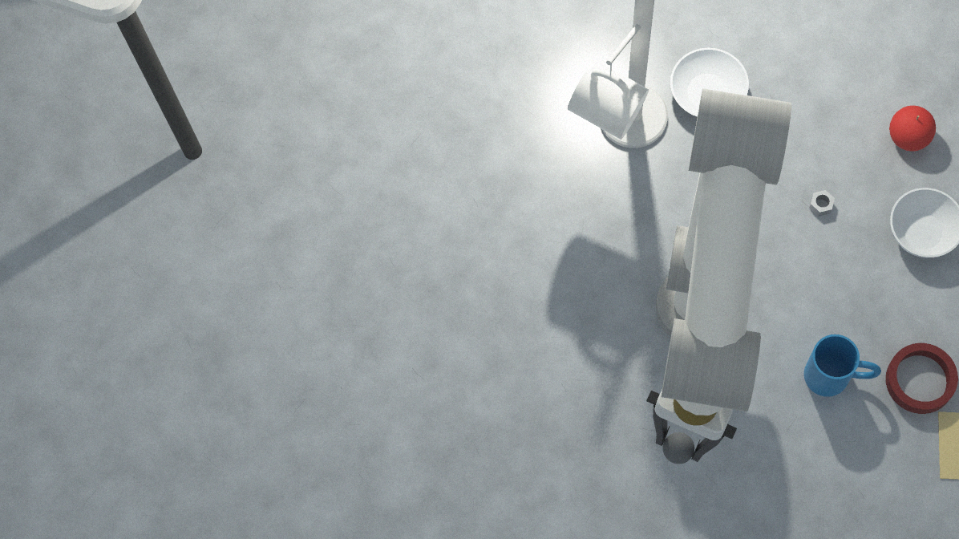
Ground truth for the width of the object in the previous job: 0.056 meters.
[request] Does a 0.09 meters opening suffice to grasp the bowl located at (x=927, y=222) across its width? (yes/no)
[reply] no
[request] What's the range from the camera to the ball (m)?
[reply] 2.07 meters
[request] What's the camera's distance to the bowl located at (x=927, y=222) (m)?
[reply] 2.47 meters
